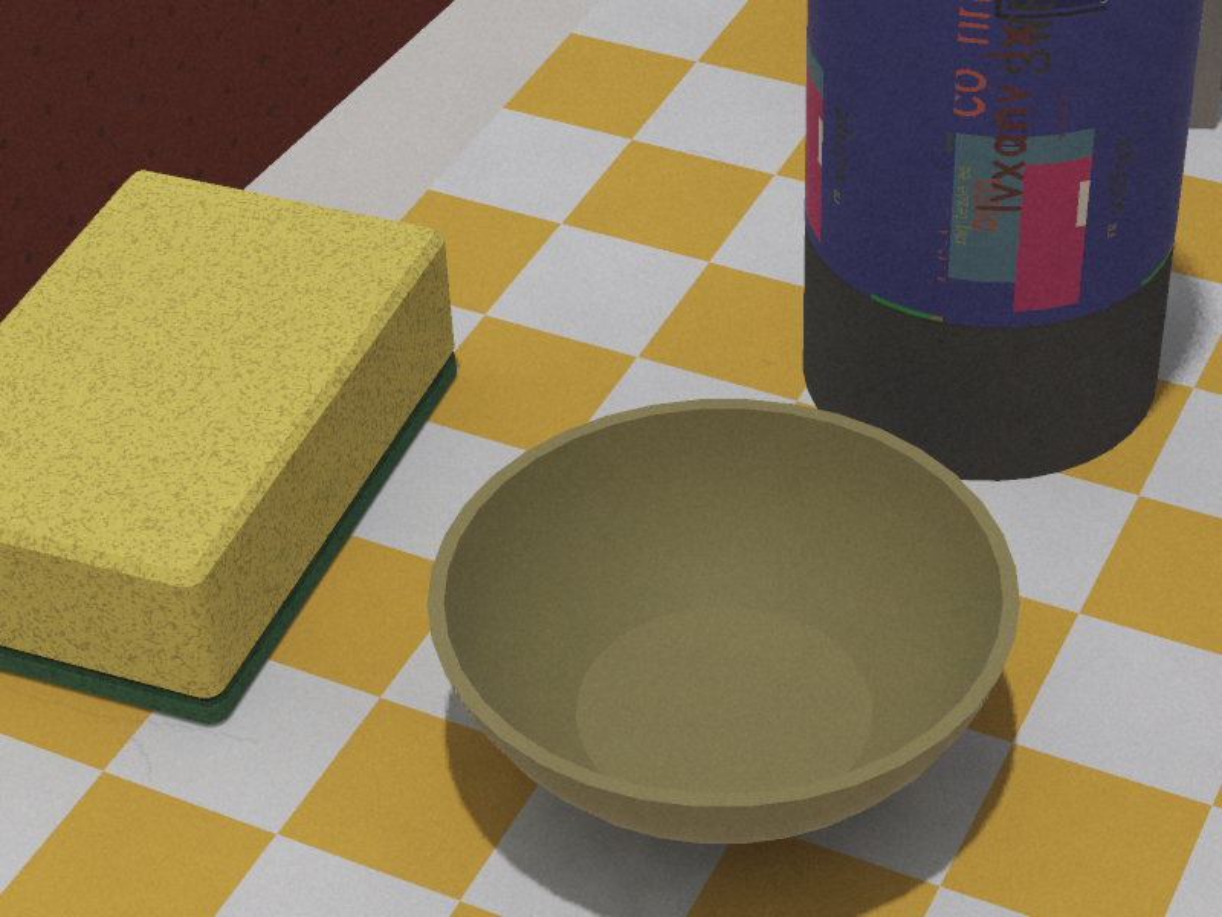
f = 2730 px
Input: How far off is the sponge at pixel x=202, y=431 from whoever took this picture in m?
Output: 0.521
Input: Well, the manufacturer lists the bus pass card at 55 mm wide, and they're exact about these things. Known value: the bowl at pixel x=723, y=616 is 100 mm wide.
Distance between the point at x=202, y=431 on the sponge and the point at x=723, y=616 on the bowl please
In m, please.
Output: 0.103
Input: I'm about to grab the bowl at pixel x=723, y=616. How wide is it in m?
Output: 0.1
